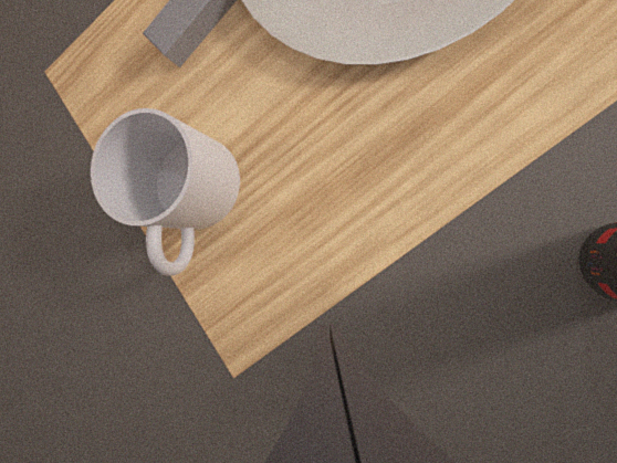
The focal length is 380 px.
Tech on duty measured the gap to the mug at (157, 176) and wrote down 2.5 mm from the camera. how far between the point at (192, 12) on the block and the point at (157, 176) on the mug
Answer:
141 mm
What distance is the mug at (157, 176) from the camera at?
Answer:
I think there's been a mix-up: it looks like 334 mm, not 2.5 mm.
